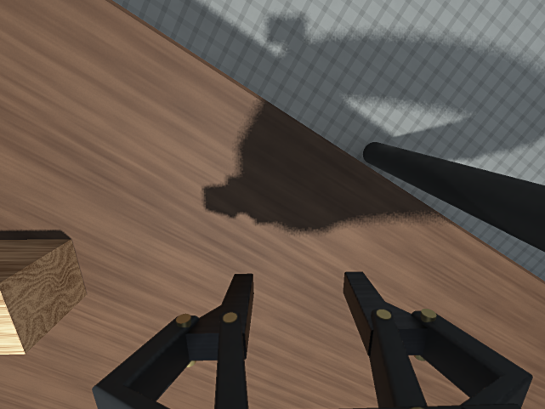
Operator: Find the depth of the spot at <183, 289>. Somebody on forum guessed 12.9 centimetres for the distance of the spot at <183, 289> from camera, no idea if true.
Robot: Approx. 20.4 centimetres.
